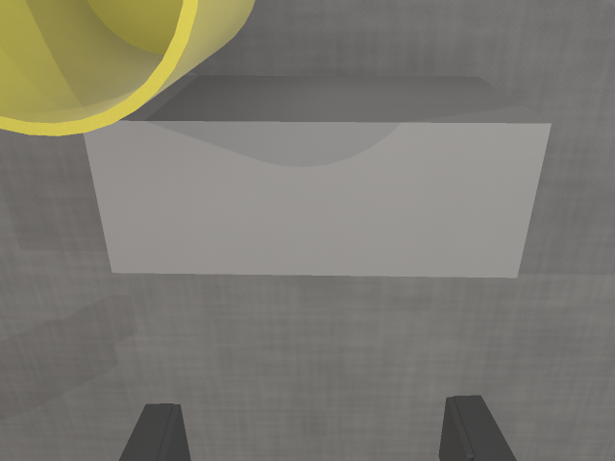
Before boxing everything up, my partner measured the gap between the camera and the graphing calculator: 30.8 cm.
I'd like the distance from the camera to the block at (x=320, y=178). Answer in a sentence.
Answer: The distance between the lens and the block at (x=320, y=178) is 15.8 cm.
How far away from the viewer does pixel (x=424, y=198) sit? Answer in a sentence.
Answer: Relative to the camera, pixel (x=424, y=198) sits at a depth of 16 cm.
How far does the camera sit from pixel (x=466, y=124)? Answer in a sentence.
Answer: Pixel (x=466, y=124) has a depth from the camera of 14.9 cm.
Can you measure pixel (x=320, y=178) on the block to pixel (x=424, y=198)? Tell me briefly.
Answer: Straight-line distance, pixel (x=320, y=178) on the block to pixel (x=424, y=198): 3.4 cm.
